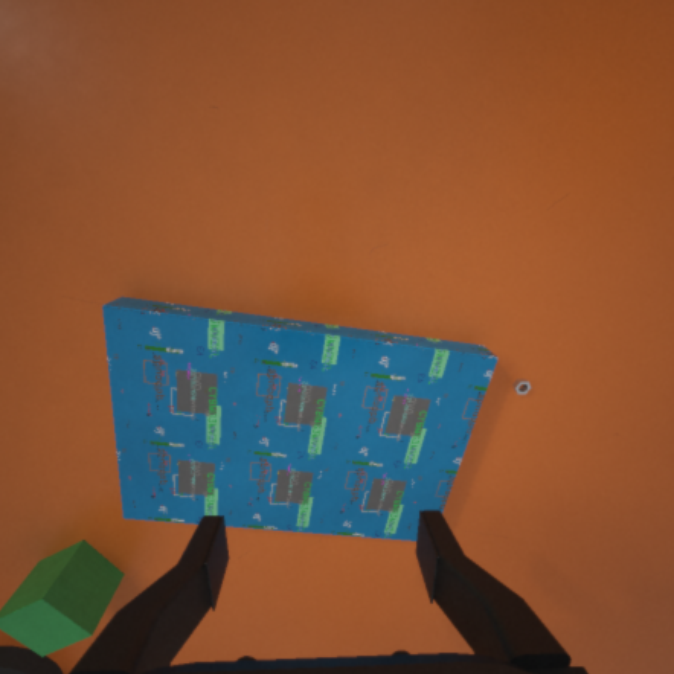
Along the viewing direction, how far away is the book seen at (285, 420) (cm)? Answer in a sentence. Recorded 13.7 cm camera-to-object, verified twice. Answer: The answer is 13.7 cm.
